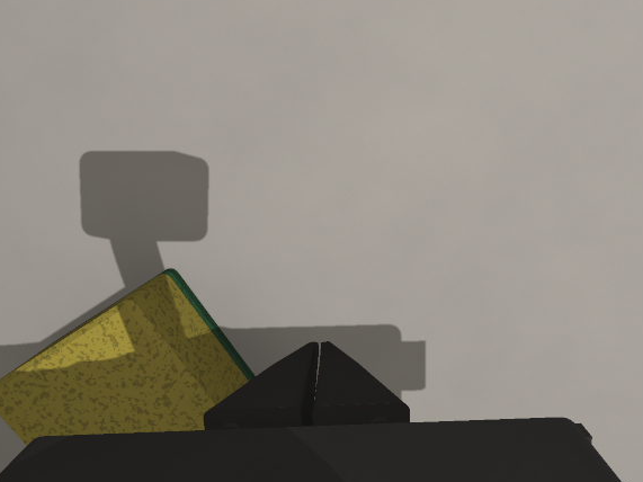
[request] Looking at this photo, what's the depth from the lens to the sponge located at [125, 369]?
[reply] 6 inches
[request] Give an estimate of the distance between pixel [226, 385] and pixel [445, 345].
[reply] 3.4 inches
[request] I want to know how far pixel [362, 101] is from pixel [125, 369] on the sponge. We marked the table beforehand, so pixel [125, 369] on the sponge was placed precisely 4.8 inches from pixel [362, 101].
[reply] 4.8 inches
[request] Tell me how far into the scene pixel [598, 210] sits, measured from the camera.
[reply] 6.5 inches
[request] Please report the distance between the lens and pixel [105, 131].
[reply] 6.8 inches
